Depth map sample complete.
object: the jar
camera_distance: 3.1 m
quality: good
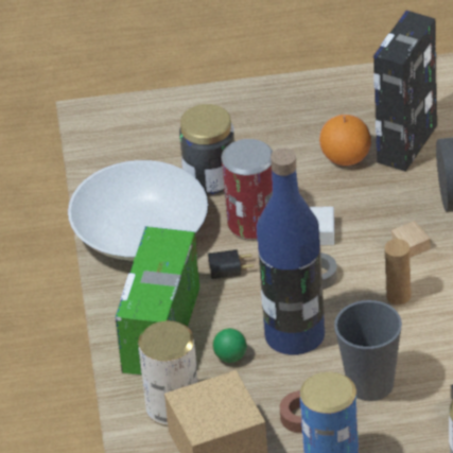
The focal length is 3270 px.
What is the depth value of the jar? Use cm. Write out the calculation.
Depth = 310.0 cm, as given
No estimate is needed, so the answer is 310.0 cm.
